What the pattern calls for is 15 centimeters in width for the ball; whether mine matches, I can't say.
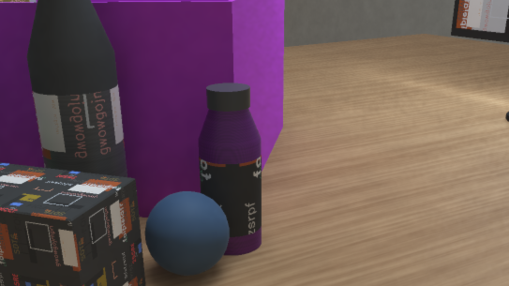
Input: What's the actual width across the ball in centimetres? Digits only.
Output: 5.4
